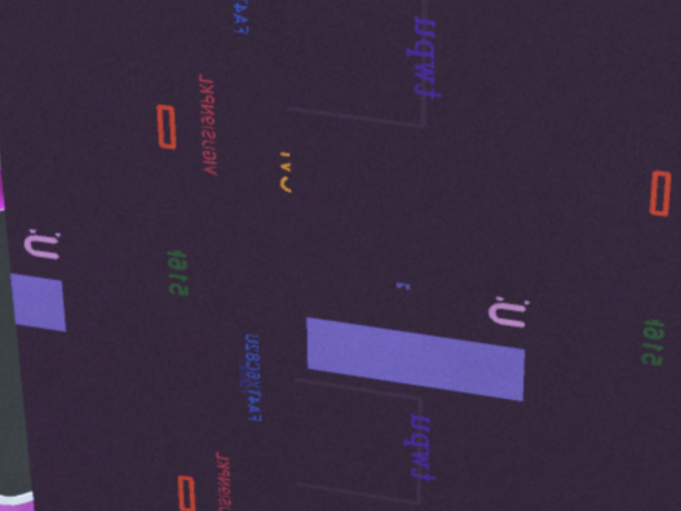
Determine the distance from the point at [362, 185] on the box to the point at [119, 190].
2.6 inches.

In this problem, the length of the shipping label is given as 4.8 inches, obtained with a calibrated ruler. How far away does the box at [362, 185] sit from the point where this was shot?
27.2 inches.

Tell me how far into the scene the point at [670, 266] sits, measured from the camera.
26.9 inches.

